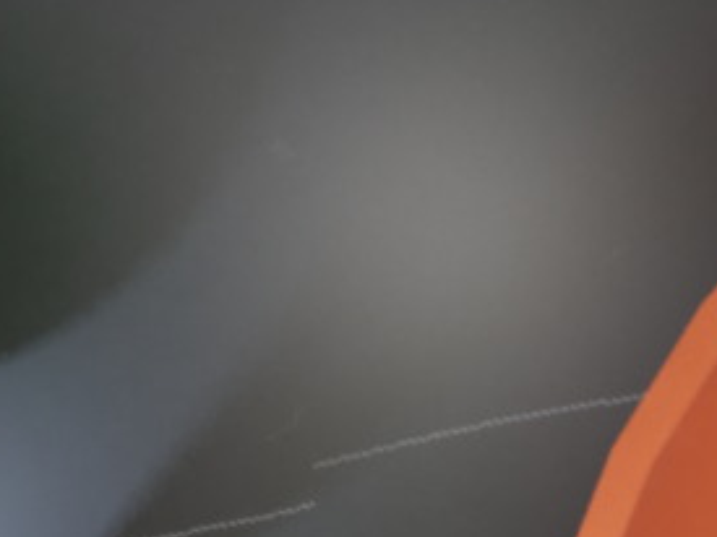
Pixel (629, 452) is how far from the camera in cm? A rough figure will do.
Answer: 7 centimetres.
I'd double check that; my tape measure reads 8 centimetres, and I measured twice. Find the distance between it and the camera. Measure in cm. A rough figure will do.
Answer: 8 centimetres.
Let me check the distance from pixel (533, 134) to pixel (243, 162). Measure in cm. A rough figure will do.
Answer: 3 centimetres.
